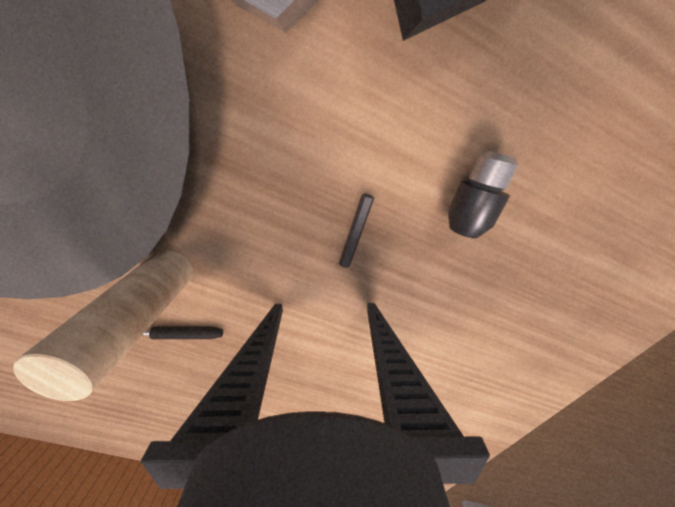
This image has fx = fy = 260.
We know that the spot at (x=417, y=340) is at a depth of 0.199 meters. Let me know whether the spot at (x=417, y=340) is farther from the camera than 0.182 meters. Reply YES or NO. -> YES.
